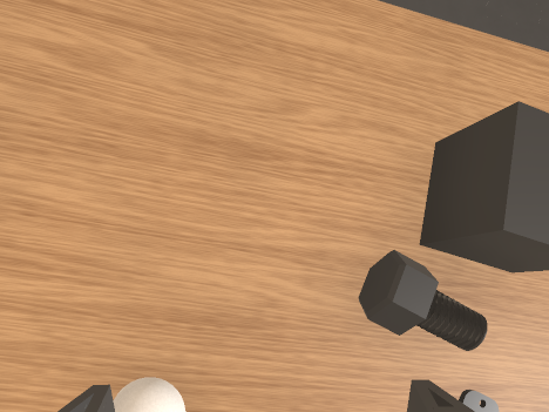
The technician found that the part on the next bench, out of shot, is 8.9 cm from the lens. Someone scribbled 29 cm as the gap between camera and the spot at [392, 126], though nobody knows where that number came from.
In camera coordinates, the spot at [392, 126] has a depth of 26.3 cm.
